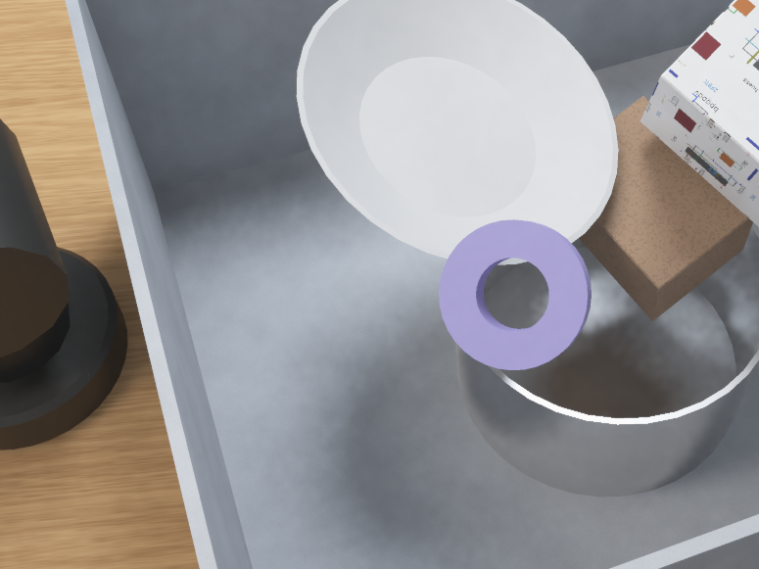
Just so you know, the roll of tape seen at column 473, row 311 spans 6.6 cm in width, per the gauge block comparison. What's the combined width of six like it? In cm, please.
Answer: 39.6 cm
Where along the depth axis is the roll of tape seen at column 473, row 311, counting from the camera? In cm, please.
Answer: 52.5 cm
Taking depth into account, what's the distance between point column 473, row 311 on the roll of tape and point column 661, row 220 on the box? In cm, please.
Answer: 12.8 cm
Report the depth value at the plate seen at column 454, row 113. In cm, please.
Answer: 61.3 cm
